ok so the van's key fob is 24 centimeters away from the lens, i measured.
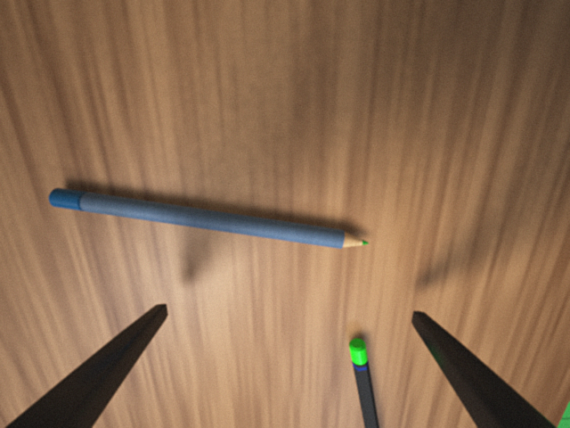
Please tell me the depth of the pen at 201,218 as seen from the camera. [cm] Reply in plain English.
The pen at 201,218 sits about 9.6 centimeters away.
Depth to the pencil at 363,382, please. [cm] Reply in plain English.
Roughly 12.1 centimeters from the viewpoint.
